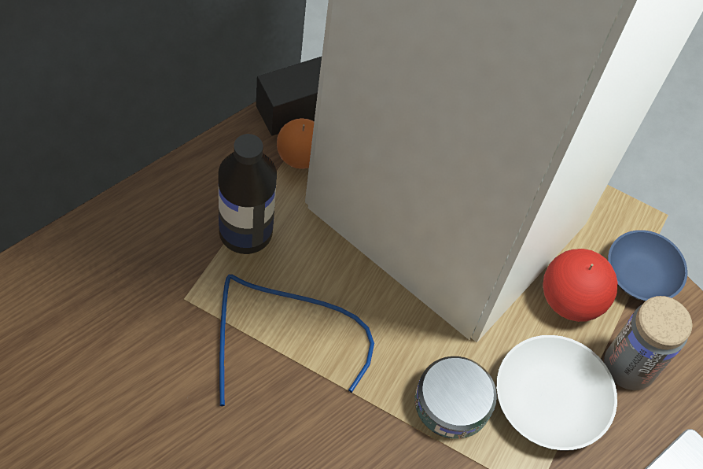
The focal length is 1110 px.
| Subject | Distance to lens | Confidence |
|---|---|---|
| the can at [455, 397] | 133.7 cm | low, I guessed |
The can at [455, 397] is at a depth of 118.7 cm.
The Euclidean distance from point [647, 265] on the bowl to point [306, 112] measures 45.1 cm.
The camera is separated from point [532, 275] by 126.7 cm.
